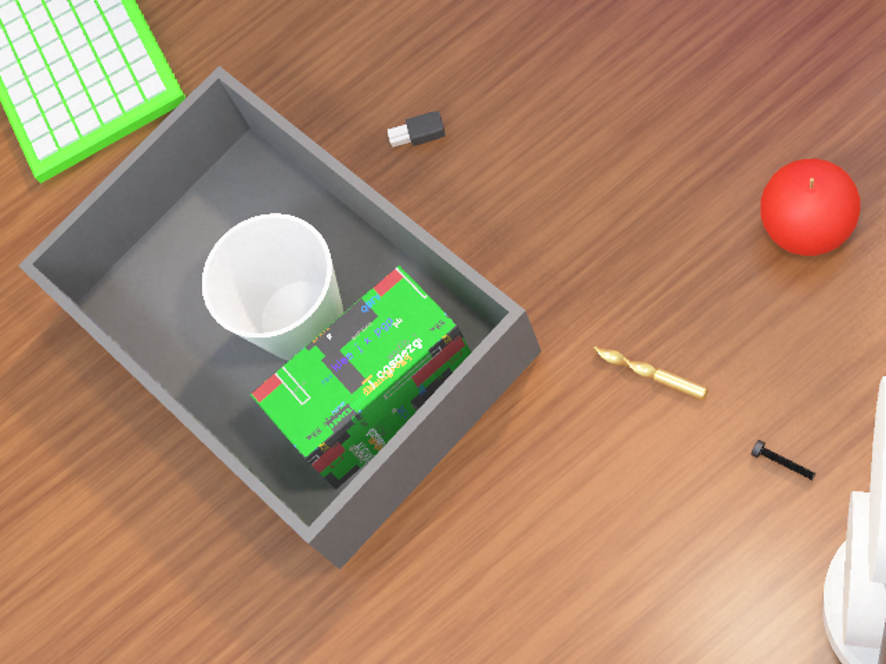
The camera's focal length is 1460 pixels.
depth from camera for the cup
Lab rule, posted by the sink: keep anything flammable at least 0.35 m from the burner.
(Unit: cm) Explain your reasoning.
Actual span ≈ 8.8 cm
Edges: (224, 325), (323, 239)
Span in the image = √((323 − 224)² + (325 − 239)²) = 131 px
Depth = focal length × actual span / span in the image = 1460 × 8.8 / 131 = 98.1 cm
